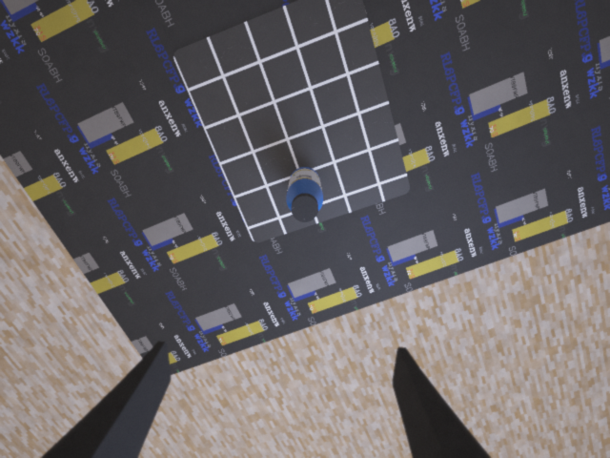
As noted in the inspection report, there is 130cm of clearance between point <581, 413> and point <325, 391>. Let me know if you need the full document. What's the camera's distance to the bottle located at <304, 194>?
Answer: About 38.7cm.
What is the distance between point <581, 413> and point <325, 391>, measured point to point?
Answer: 130cm.
